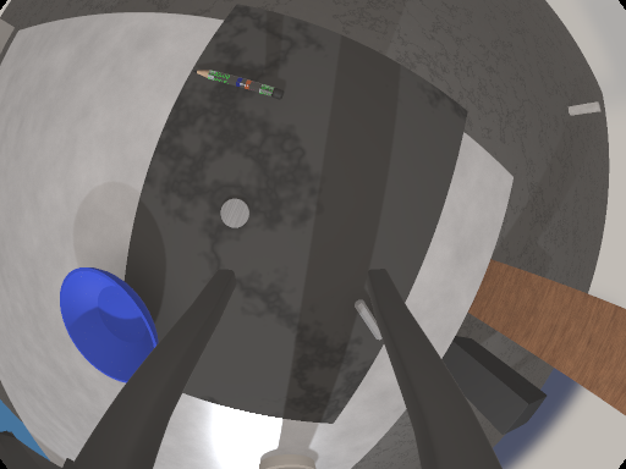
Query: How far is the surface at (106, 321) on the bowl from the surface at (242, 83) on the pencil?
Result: 268 mm.
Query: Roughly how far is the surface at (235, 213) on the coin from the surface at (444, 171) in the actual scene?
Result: 201 mm.
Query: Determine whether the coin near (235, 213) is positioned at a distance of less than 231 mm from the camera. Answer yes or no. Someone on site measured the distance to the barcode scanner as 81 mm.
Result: Yes.
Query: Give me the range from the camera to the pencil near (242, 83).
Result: 162 mm.
